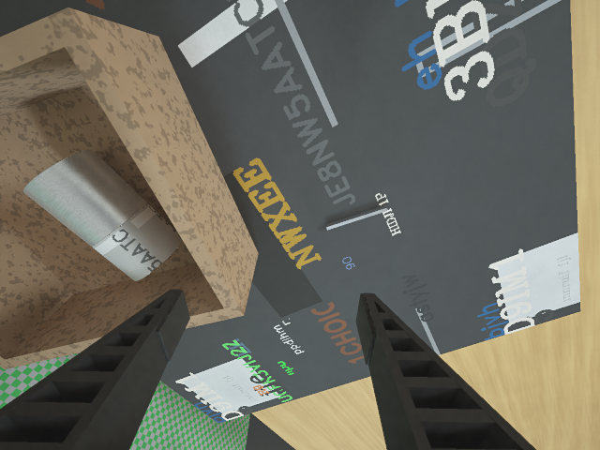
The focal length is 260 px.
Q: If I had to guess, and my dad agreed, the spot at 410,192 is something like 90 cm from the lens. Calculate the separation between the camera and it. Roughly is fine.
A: ~15 cm
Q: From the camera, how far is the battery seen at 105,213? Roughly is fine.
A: ~12 cm
